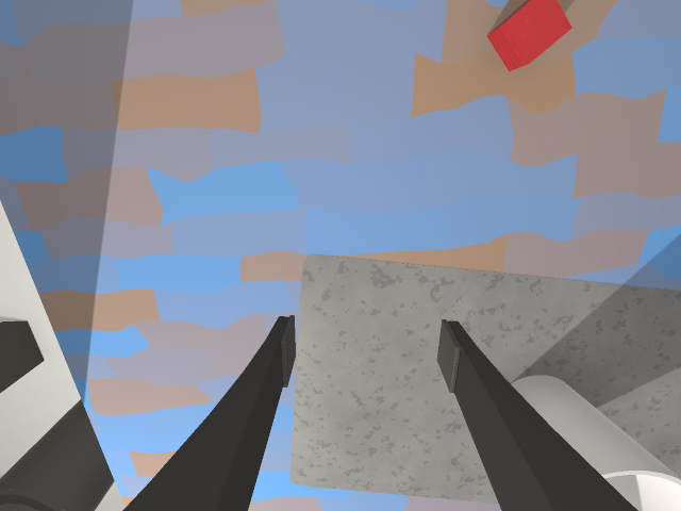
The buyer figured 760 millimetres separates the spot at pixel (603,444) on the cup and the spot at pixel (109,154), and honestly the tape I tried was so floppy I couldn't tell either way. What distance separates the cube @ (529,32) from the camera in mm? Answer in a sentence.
The cube @ (529,32) has a depth from the camera of 160 millimetres.
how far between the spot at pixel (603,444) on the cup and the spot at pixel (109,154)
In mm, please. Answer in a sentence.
The distance from the spot at pixel (603,444) on the cup to the spot at pixel (109,154) is 338 millimetres.
